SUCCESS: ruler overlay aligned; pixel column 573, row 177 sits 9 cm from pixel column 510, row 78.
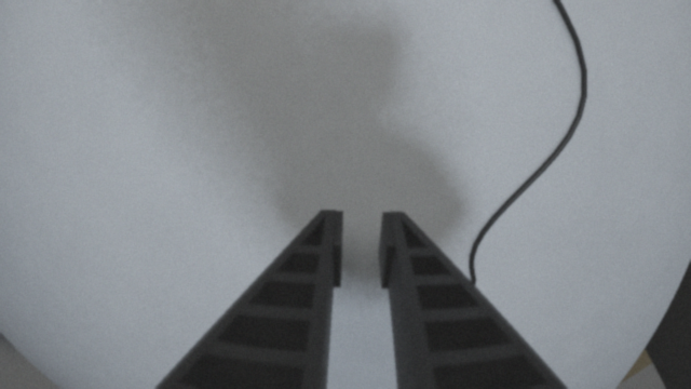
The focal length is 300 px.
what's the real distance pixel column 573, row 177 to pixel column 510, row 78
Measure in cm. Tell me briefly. 9 cm
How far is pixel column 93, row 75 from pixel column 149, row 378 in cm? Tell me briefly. Straight line: 49.5 cm.
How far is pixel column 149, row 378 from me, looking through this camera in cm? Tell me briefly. 37.6 cm from the camera.
